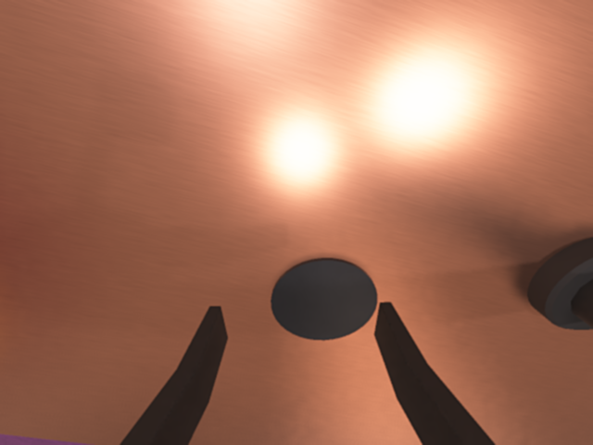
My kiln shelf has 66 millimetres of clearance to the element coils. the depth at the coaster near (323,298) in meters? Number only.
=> 0.211
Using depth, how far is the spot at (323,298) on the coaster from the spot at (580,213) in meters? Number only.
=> 0.212
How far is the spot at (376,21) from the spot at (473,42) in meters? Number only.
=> 0.057
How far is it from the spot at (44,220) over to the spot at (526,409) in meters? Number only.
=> 0.566
